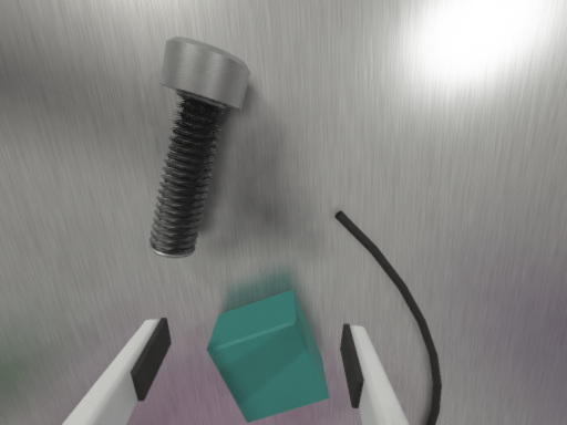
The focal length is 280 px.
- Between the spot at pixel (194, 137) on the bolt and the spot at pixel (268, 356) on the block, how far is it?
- 10.1 cm
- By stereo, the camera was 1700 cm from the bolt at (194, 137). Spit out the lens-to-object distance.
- About 10.7 cm, going by the photo. Is 1700 cm a typo?
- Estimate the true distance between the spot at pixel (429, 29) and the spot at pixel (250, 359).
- 16.3 cm
